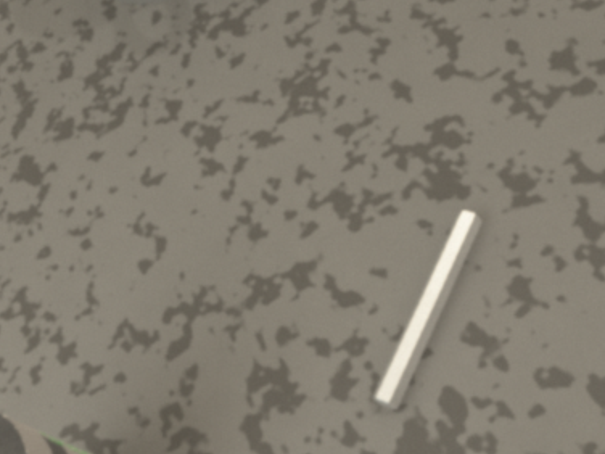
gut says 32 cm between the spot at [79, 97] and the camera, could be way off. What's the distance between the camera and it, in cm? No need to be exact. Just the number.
37

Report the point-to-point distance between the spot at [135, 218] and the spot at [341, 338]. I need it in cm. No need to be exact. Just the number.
11

